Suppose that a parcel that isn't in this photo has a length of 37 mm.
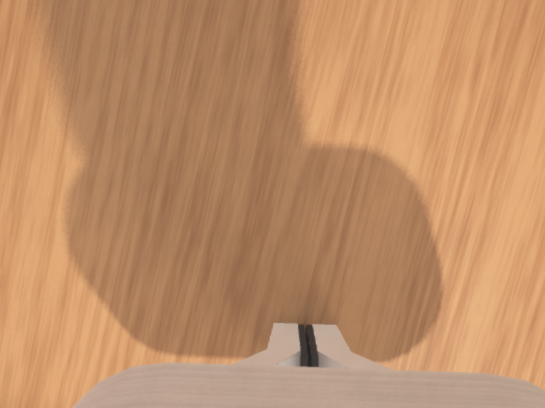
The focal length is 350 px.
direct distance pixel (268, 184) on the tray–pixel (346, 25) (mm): 68
